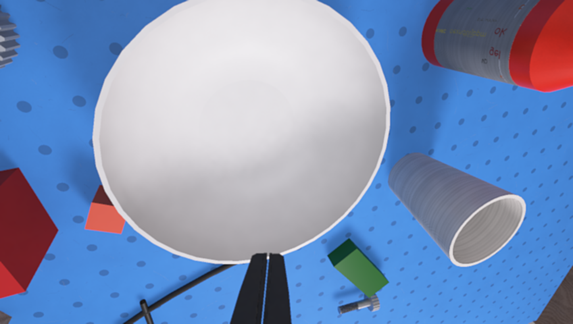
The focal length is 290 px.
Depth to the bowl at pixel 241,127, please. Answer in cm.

Roughly 22.9 cm from the viewpoint.

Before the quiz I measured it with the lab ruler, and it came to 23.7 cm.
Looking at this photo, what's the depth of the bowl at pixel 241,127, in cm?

The depth is 23.7 cm.

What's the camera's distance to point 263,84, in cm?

It's 22.6 cm away.

